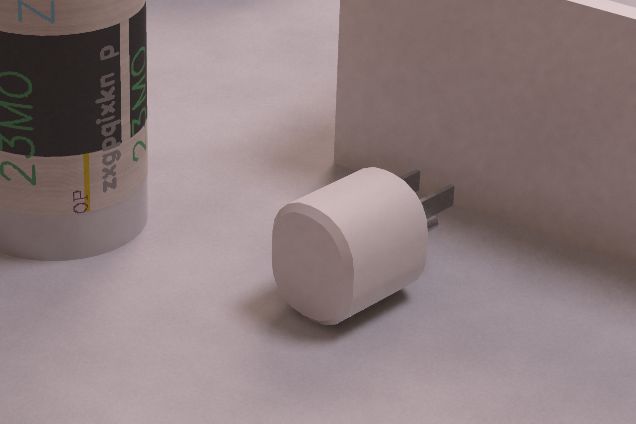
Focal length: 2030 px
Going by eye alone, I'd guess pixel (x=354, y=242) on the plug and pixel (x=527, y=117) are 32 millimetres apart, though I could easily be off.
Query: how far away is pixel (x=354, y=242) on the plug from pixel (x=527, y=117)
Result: 82 millimetres.
